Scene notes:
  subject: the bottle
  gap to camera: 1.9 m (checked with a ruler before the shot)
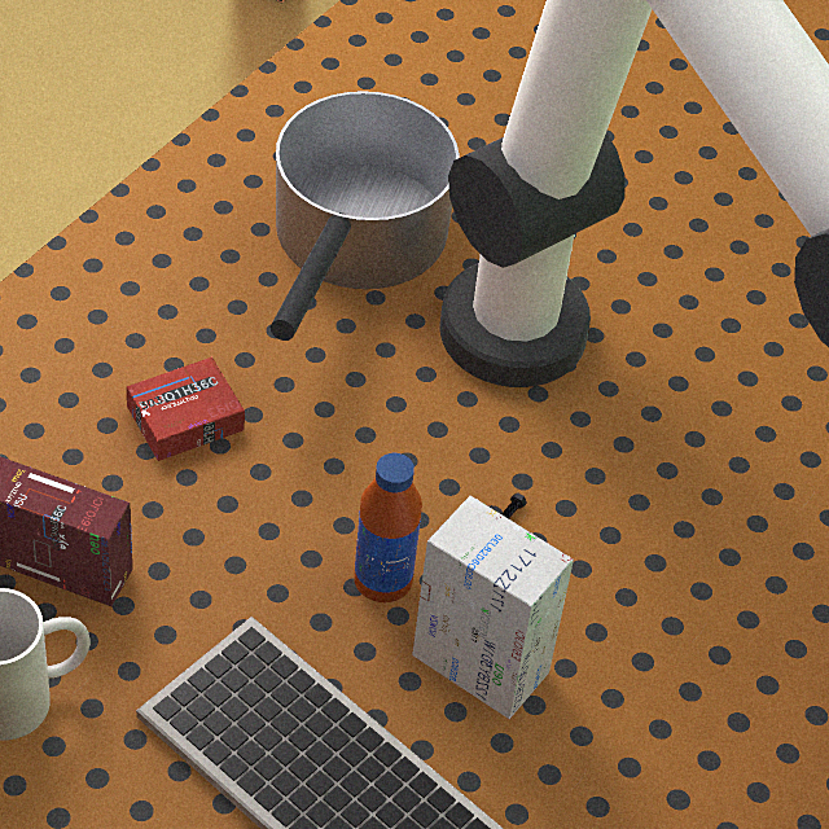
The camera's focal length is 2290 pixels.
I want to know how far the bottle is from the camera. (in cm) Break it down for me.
Distance from the camera = 190.0 cm (as stated)
No estimate is needed, so the answer is 190.0 cm.
